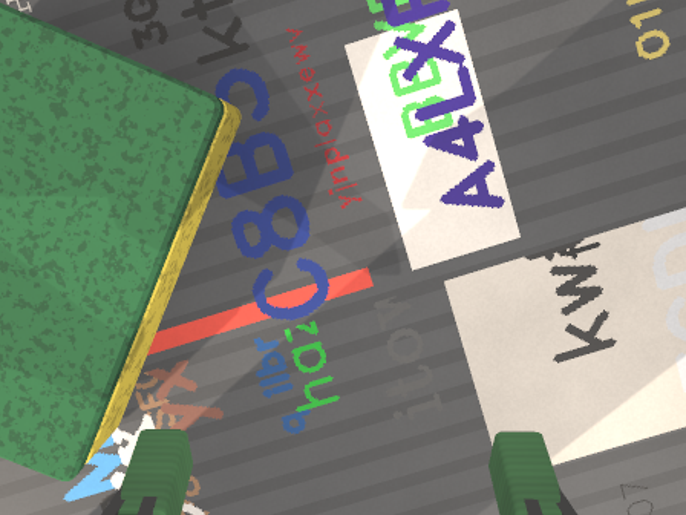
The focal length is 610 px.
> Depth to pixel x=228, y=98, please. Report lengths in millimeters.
151
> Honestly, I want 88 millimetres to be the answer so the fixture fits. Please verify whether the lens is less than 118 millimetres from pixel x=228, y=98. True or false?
False.
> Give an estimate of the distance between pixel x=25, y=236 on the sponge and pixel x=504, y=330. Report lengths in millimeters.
117
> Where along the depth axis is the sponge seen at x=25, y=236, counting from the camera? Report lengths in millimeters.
127
